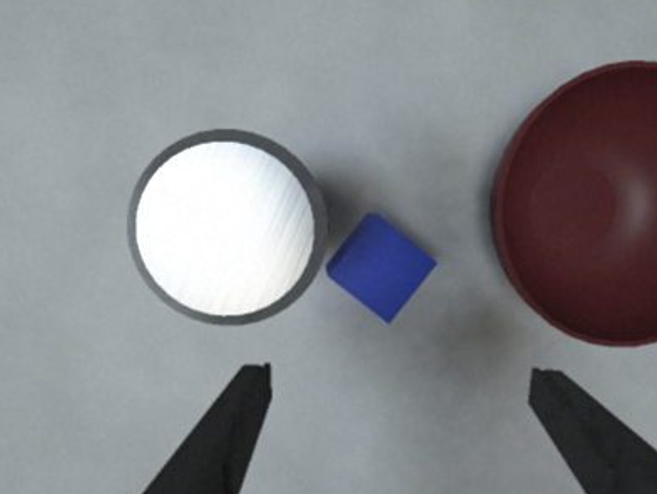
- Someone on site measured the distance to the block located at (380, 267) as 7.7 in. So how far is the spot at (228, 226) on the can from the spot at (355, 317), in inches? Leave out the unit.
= 5.5
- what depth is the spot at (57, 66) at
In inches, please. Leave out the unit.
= 8.5
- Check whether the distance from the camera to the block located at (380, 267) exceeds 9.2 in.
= nope
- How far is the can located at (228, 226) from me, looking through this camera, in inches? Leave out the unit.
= 4.1
